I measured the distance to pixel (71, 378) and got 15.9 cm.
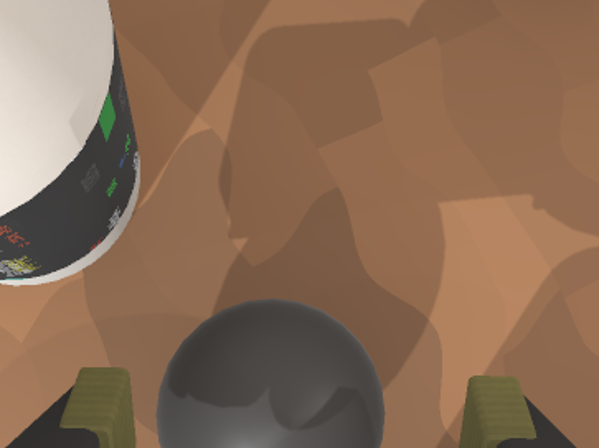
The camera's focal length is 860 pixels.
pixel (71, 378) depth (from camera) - 15.9 cm
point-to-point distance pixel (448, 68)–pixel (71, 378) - 9.7 cm
